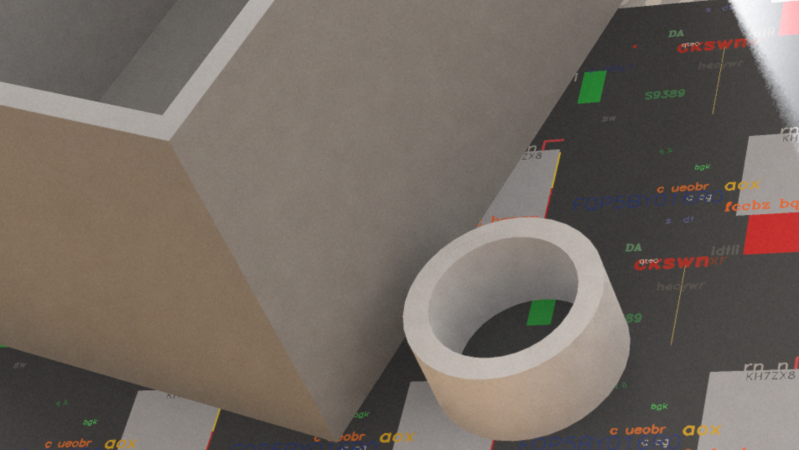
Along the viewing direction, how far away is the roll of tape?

That's 116.2 centimetres.

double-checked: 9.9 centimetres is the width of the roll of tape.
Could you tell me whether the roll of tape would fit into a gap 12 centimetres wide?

yes

